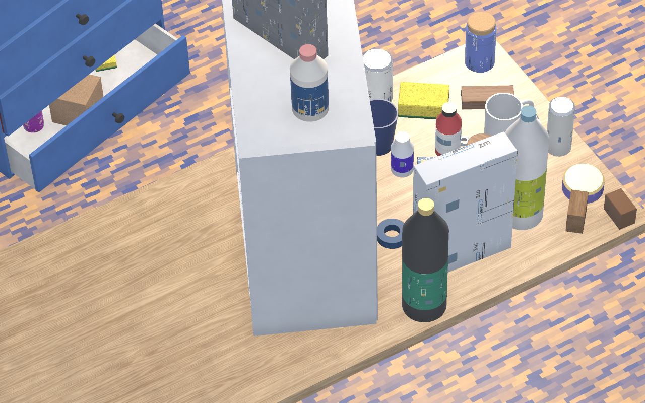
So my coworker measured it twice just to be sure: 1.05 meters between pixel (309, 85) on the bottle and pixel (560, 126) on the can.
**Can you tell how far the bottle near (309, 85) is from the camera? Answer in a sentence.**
It's 5.05 meters away.

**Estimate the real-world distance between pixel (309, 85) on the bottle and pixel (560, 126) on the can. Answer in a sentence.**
I'll go with the given 1.05 meters.

